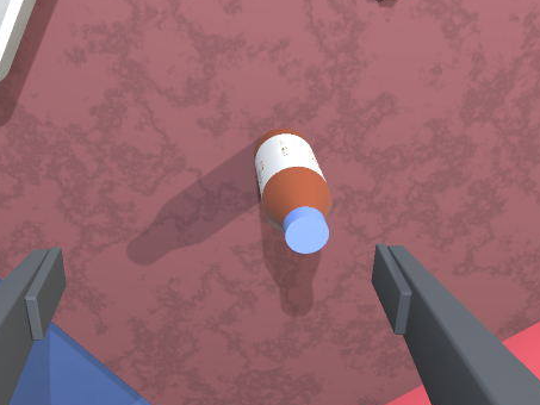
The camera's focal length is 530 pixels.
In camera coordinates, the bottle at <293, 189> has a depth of 38.6 cm.
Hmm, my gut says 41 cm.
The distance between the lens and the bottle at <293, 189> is 38.6 cm.
